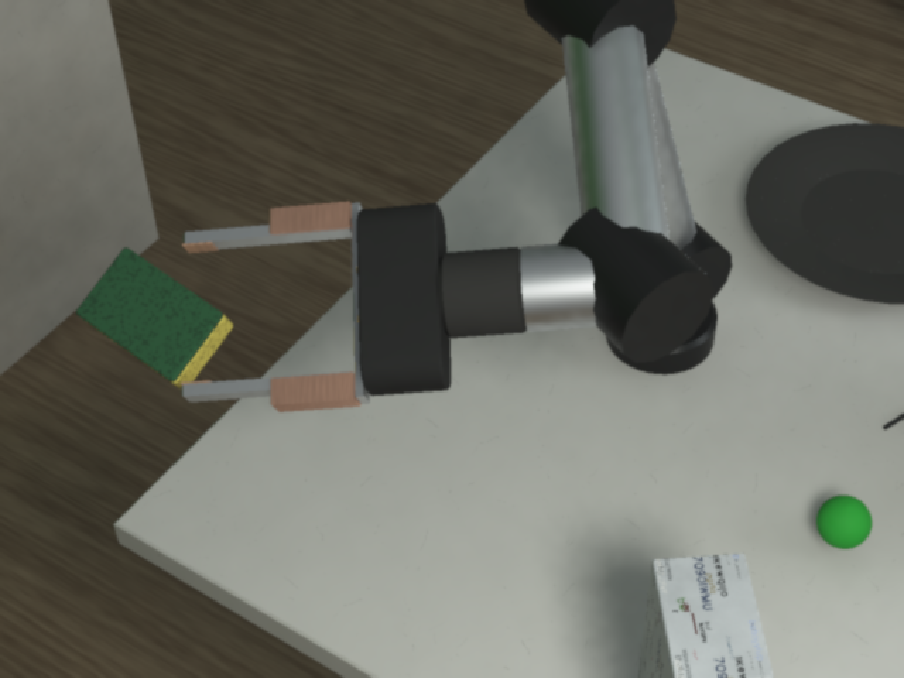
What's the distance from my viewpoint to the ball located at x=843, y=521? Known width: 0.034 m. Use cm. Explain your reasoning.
Actual size ≈ 3.4 cm (as stated)
Opposite edges: (817, 521), (870, 521)
Apparent size = 870 - 817 = 53 px
Focal length ≈ 1580 px
Depth = focal length · actual size / apparent size = 1580 · 3.4 / 53 = 101.4 cm
